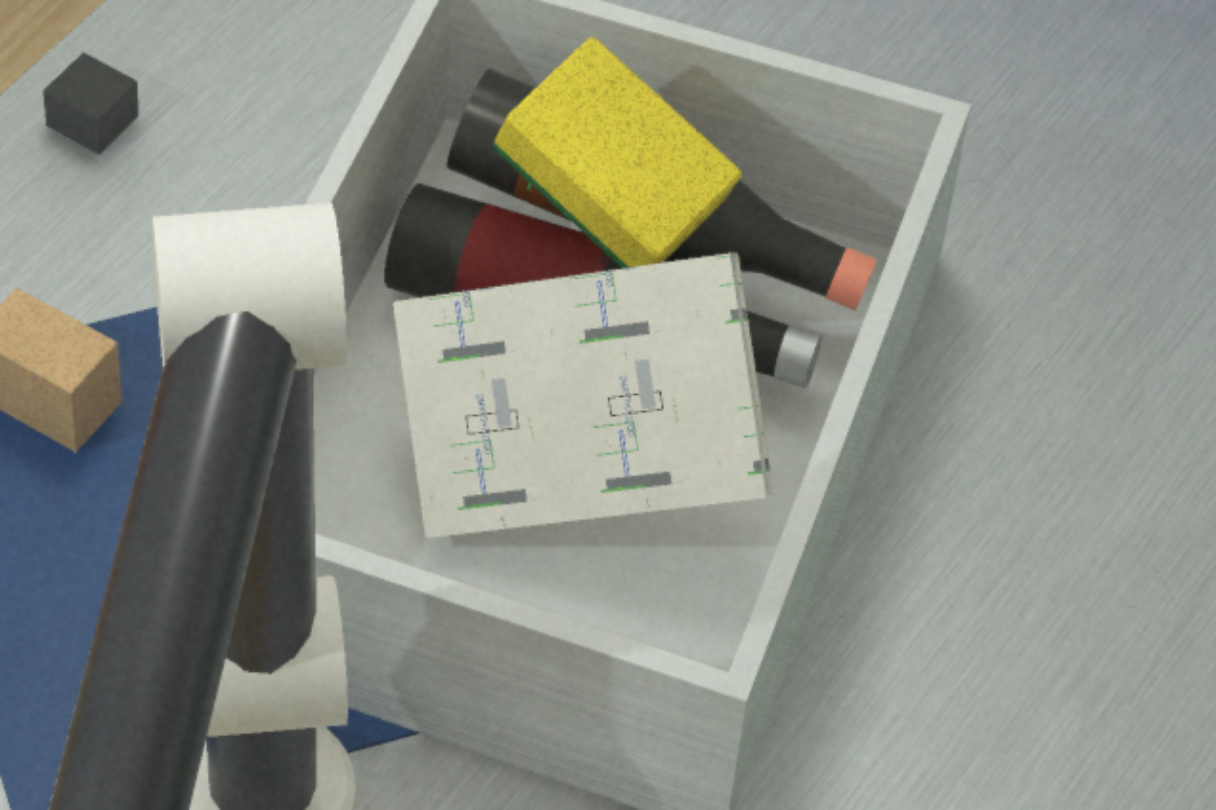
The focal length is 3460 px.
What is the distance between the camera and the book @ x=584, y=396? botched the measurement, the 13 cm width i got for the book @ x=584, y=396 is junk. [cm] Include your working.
Physical size: about 12.2 cm
Edges: (565, 277), (600, 517)
Size in the image = sqrt((600 - 565)^2 + (517 - 277)^2) = 243 px
Distance = focal length * physical size / size in the image = 3460 * 12.2 / 243 = 173.7 cm
